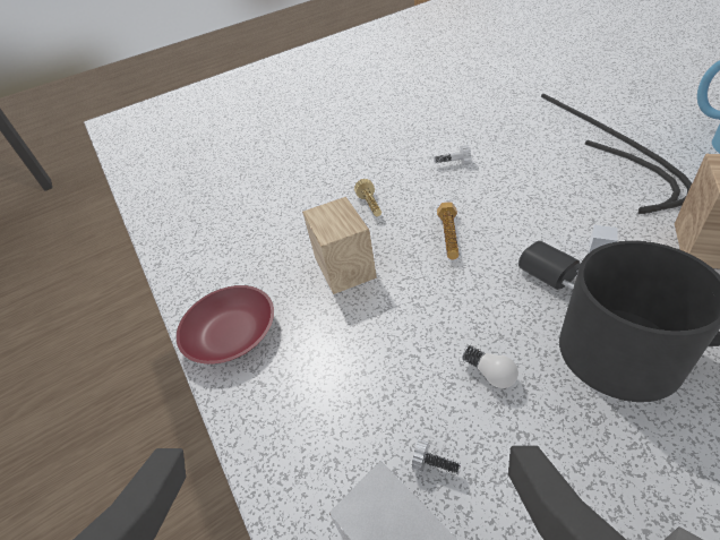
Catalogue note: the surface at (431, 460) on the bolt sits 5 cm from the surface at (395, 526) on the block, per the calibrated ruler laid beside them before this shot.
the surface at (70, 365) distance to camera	103 cm.
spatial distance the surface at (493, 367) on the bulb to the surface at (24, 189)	211 cm.
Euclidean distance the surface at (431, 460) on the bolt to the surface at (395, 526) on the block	5 cm.
